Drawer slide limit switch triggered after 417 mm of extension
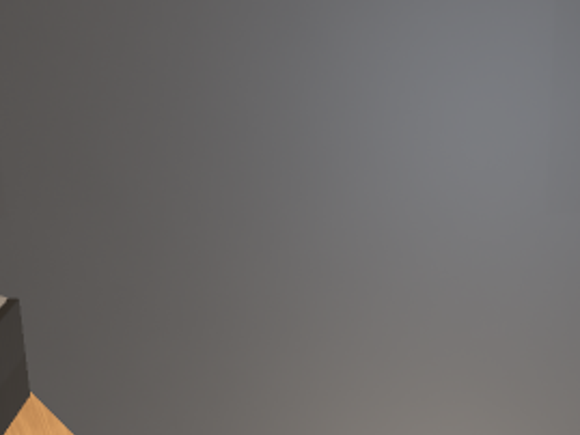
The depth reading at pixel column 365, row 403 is 241 mm.
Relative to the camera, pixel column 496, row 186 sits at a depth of 218 mm.
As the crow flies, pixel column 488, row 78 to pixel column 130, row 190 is 87 mm.
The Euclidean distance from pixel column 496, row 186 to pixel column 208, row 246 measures 70 mm.
